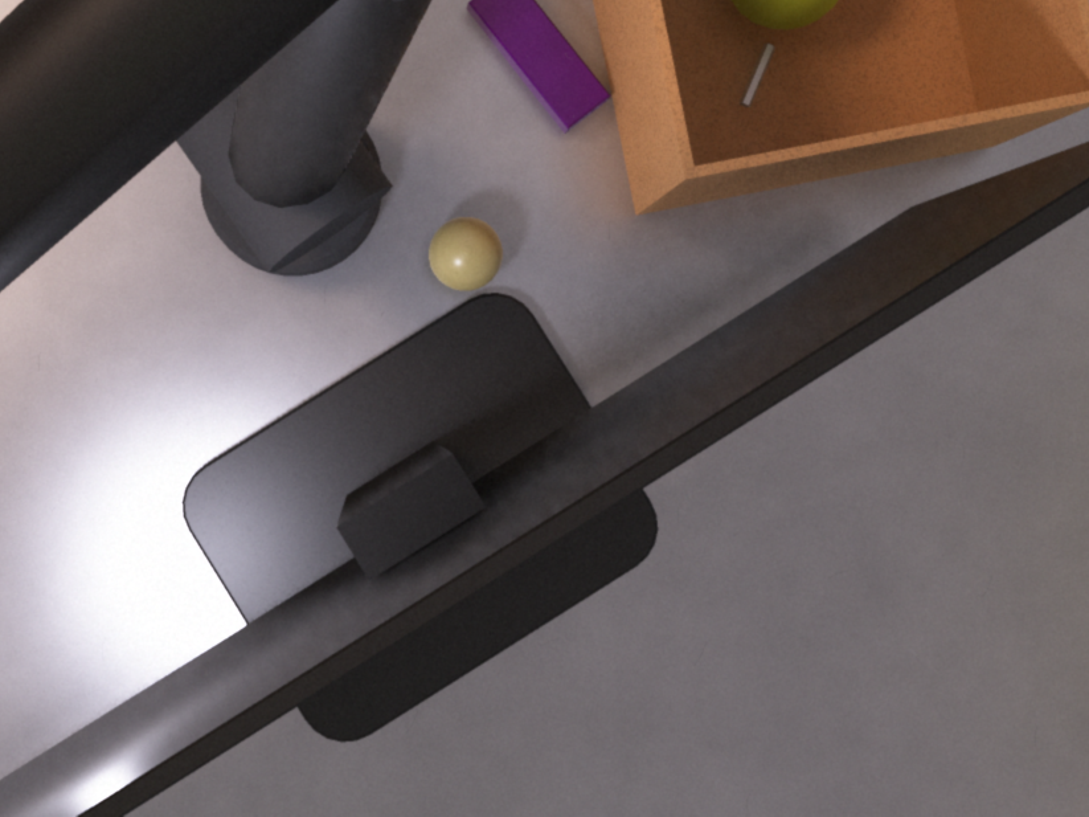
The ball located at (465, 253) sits 1017 mm from the camera.
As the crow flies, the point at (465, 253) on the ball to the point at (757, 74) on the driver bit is 193 mm.
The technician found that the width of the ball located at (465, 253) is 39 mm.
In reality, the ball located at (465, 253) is 39 mm wide.
